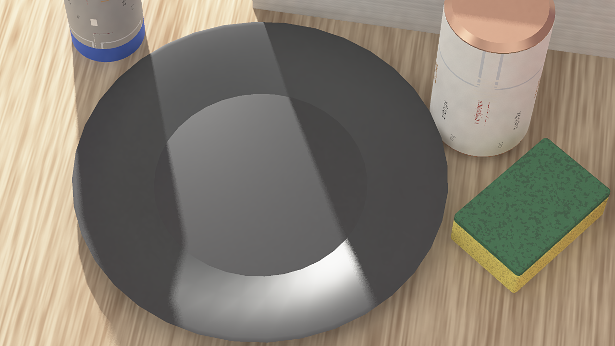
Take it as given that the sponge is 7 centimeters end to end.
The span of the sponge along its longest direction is 7 centimeters.
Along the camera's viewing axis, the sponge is 74 centimeters out.
